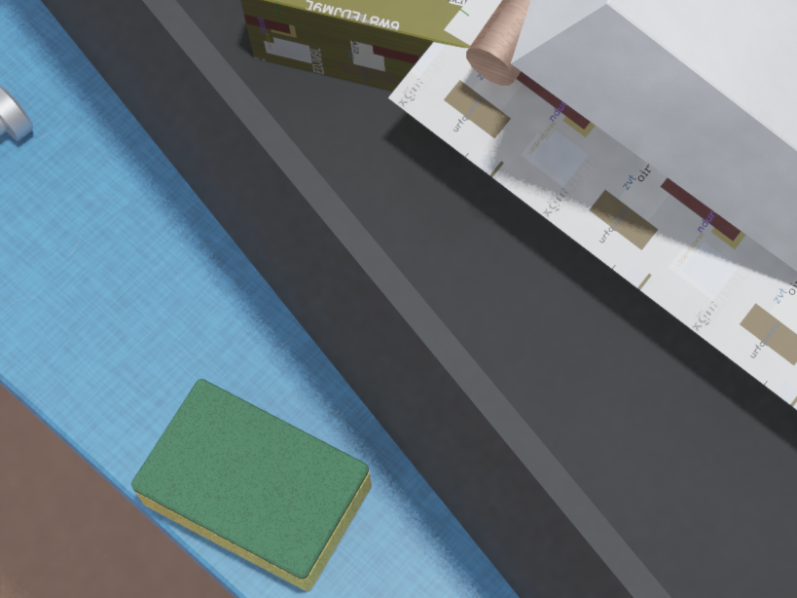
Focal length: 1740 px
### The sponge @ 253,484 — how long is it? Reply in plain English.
The overall length of the sponge @ 253,484 works out to 0.099 m.

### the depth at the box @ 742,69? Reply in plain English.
The box @ 742,69 is at a depth of 0.745 m.

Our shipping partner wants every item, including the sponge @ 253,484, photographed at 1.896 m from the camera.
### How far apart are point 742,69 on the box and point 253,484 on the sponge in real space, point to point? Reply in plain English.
In the real scene, point 742,69 on the box and point 253,484 on the sponge are separated by 0.303 m, point to point.

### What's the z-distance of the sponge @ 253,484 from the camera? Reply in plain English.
Relative to the camera, the sponge @ 253,484 sits at a depth of 0.821 m.

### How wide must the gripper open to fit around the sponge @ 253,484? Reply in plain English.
The sponge @ 253,484 measures 0.065 m across.

